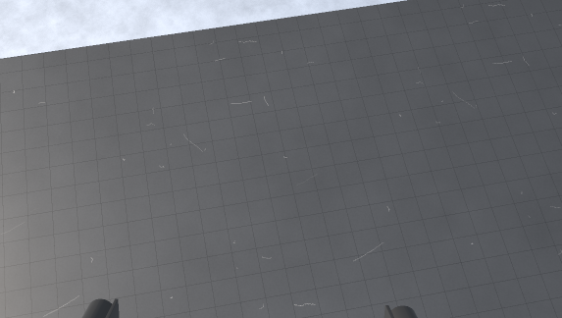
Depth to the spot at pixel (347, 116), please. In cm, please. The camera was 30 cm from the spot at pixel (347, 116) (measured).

30 cm

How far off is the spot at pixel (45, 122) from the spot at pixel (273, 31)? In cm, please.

13.8 cm

